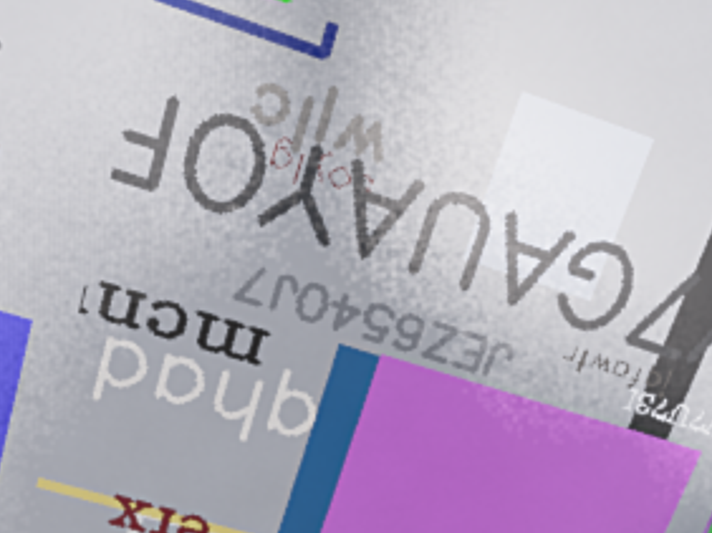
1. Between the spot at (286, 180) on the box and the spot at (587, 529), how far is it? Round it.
Around 5 centimeters, point to point.
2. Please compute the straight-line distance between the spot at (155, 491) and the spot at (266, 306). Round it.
They're about 2 centimeters apart.
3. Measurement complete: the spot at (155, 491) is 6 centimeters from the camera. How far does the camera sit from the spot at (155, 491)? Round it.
6 centimeters, as you mentioned.
